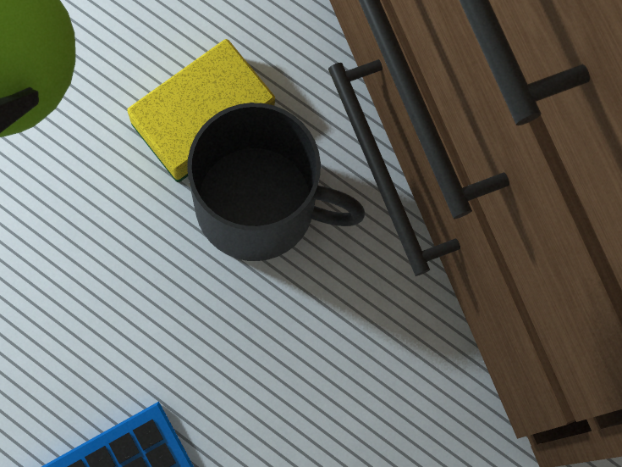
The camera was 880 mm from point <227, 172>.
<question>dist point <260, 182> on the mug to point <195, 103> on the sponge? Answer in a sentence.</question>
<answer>I get 79 mm.</answer>
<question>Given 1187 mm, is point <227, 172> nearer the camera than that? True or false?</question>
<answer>true</answer>
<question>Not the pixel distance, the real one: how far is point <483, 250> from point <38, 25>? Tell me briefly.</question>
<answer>356 mm</answer>
